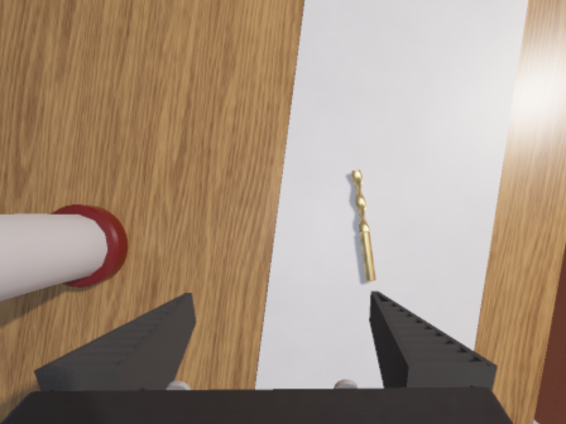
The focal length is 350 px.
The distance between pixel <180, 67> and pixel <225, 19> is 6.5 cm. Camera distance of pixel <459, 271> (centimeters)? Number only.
33.6
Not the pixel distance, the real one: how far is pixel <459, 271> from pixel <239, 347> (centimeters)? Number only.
23.4
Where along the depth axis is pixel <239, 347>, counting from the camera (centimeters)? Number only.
35.7
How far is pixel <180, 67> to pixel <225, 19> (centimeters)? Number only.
6.5
